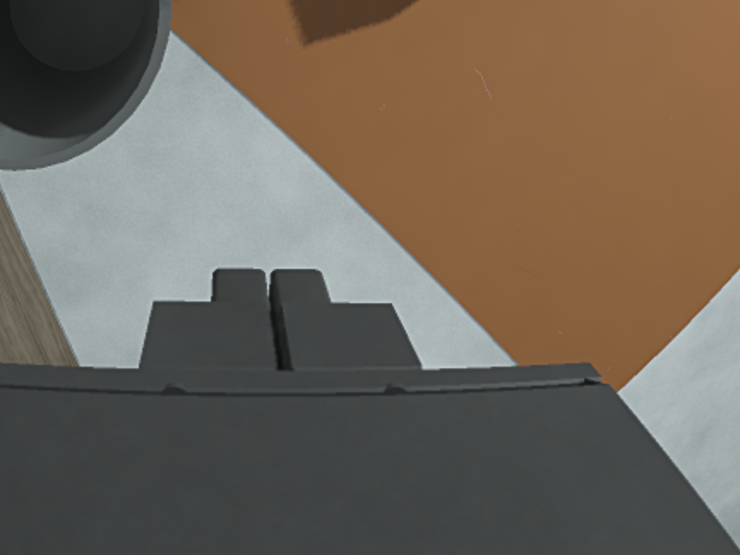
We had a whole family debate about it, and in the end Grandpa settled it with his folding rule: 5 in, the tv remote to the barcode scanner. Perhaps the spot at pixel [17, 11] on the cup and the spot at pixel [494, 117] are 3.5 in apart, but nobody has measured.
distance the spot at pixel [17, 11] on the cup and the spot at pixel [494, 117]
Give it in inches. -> 7.8 in
